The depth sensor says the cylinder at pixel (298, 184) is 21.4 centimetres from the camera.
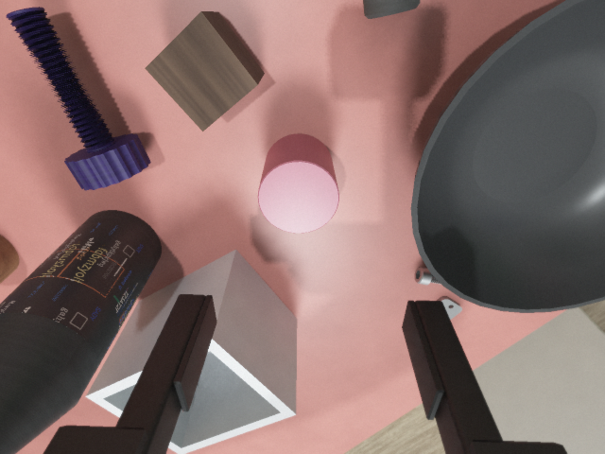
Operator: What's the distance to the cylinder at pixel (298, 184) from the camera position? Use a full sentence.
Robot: The distance between the lens and the cylinder at pixel (298, 184) is 21.4 centimetres.
